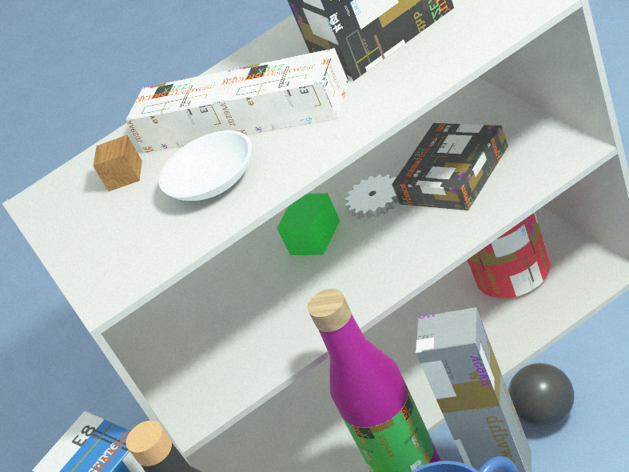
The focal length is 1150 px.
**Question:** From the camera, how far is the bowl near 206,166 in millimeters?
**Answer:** Its depth is about 937 mm.

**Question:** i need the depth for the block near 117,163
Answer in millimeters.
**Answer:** Somewhere near 957 mm.

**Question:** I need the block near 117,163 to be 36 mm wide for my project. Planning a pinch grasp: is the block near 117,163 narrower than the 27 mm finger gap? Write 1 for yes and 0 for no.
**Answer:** 0

